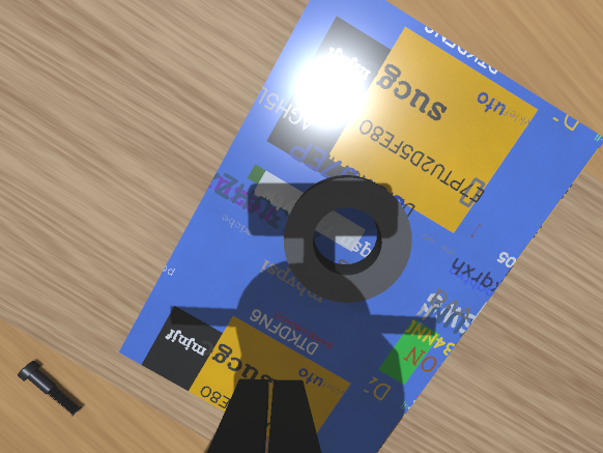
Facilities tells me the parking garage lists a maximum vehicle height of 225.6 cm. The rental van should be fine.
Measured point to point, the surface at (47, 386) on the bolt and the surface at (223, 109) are 20.8 cm apart.
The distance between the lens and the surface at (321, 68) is 20.3 cm.
